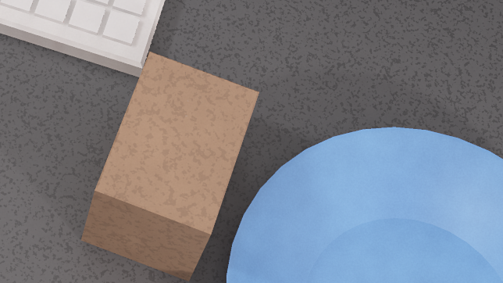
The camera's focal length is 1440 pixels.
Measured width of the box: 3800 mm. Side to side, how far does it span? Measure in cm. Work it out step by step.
3800 mm can't be right, so I'll go by the picture.
Depth ~ 67.4 cm
Edge pixels: (112, 144), (226, 187)
Span in pixels = sqrt((226 - 112)**2 + (187 - 144)**2) = 122 px
Physical span = depth * span in pixels / focal length = 67.4 * 122 / 1440 = 5.7 cm
